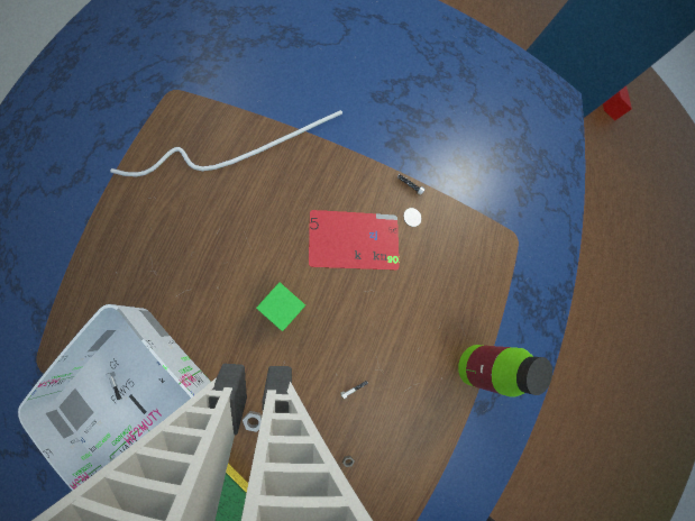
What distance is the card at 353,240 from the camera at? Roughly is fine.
31 cm
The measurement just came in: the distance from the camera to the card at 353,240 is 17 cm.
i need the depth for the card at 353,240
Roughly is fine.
17 cm
